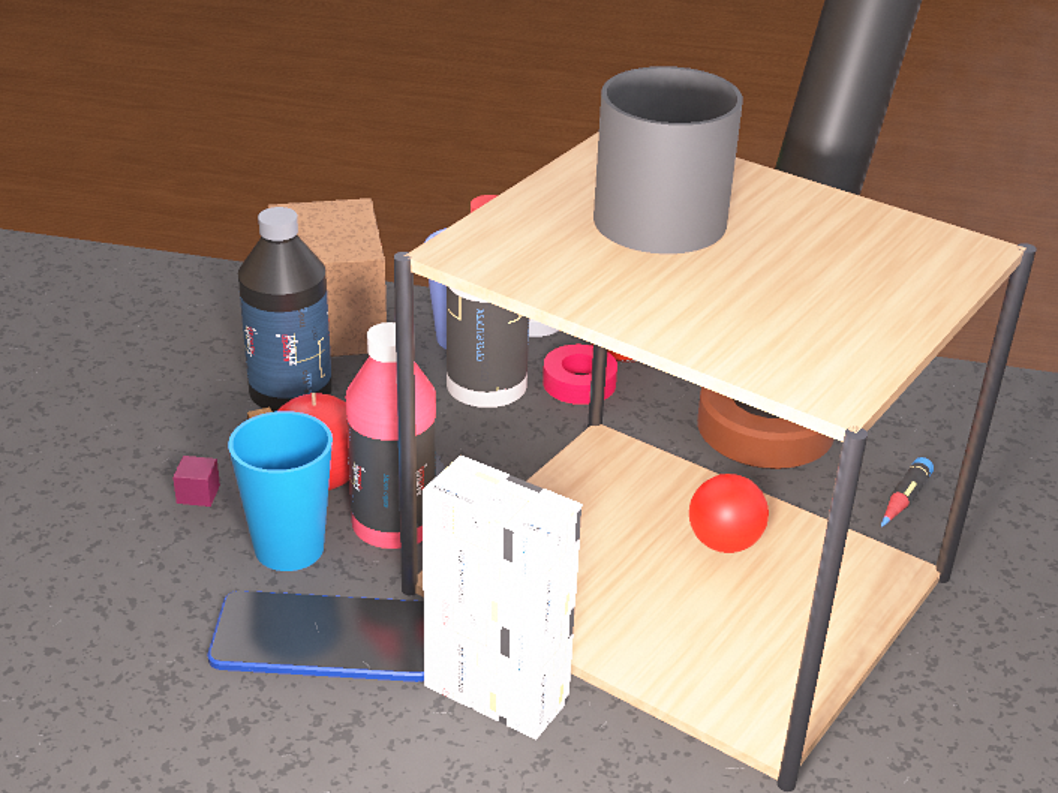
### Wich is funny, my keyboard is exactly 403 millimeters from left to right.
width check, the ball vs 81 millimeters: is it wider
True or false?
False

